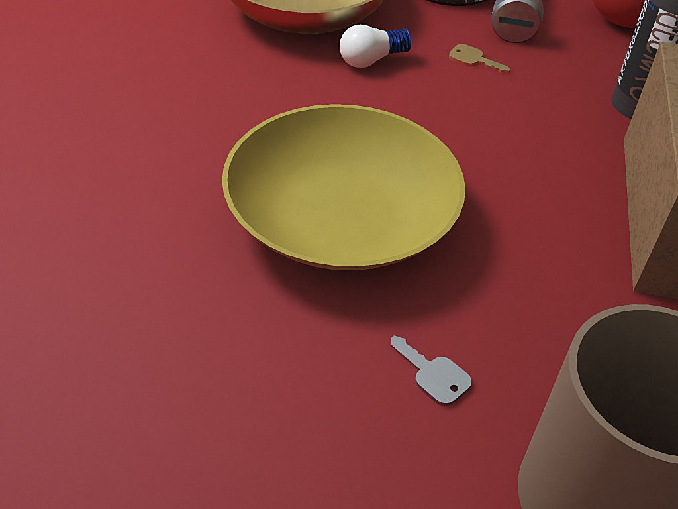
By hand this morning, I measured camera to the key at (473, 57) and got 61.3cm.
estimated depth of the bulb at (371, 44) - 58.1cm
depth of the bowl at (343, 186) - 50.6cm
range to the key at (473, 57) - 61.3cm
